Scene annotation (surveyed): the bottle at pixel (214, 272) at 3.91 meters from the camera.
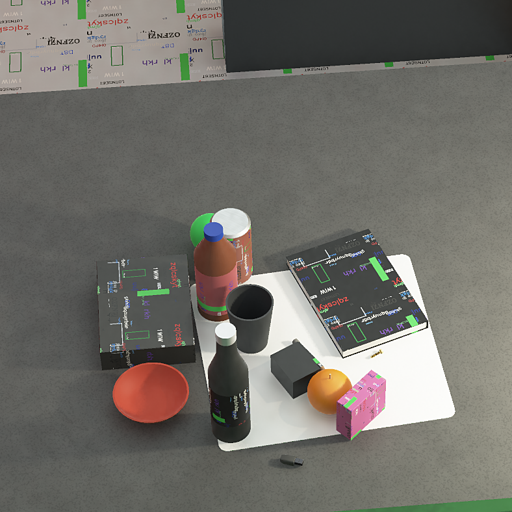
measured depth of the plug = 3.77 meters
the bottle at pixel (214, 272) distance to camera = 3.91 meters
